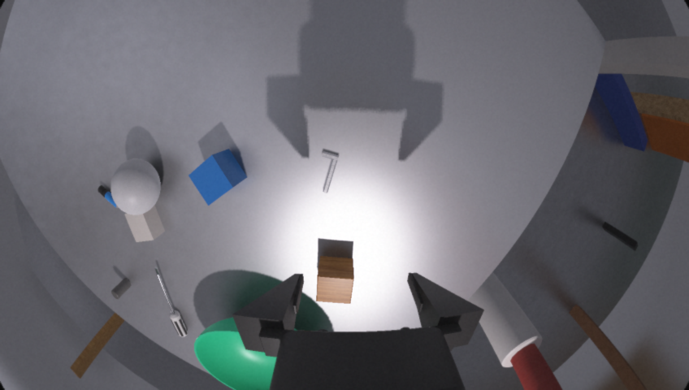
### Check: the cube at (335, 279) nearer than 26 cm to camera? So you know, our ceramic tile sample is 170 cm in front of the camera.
Yes

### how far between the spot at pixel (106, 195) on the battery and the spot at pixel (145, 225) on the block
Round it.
9 cm

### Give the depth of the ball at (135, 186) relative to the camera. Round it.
16 cm

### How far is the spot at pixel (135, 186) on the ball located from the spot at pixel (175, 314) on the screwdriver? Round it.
21 cm

